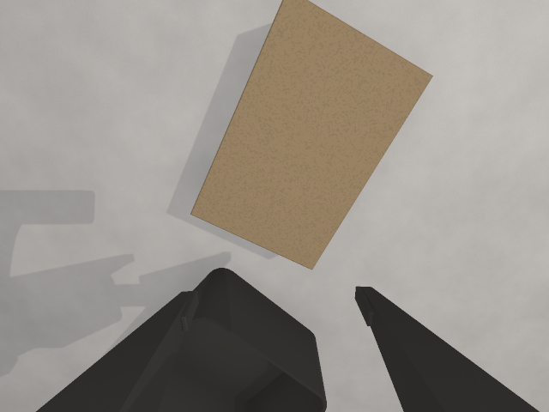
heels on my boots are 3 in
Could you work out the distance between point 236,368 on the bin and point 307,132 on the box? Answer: Looks like 9.8 in.
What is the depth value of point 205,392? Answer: Somewhere near 10.7 in.
